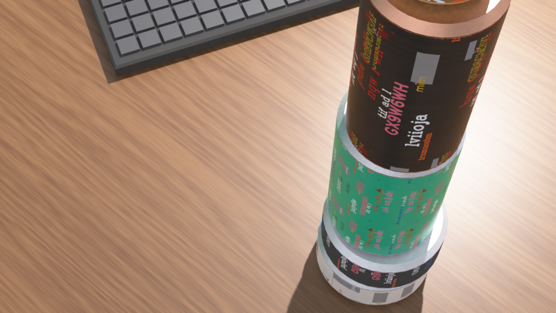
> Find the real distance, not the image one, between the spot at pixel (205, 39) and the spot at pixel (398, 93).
about 0.351 m
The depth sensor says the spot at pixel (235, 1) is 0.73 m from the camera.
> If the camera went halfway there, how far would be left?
0.365 m
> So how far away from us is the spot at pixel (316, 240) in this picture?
about 0.63 m
